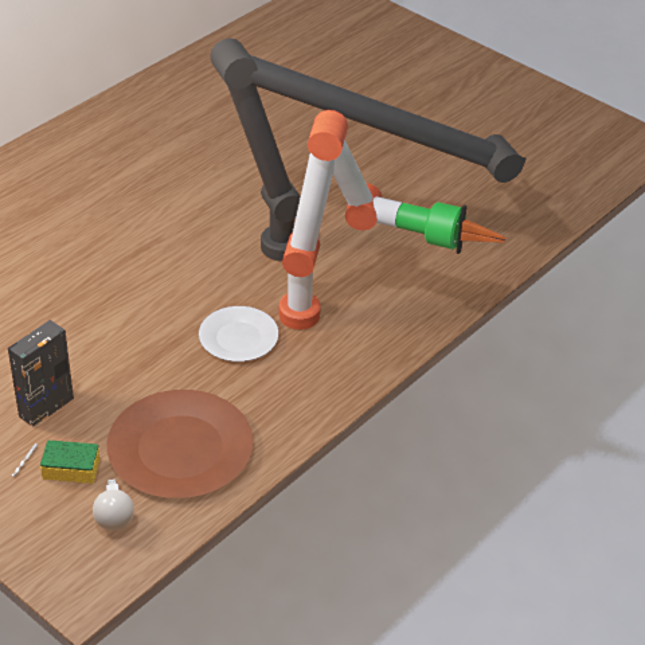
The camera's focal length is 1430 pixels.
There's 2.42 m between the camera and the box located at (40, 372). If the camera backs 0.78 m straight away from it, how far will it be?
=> 3.2 m
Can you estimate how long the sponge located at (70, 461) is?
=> ~0.09 m
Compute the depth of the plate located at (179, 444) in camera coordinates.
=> ~2.46 m
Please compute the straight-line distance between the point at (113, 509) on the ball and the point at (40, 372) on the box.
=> ~0.29 m
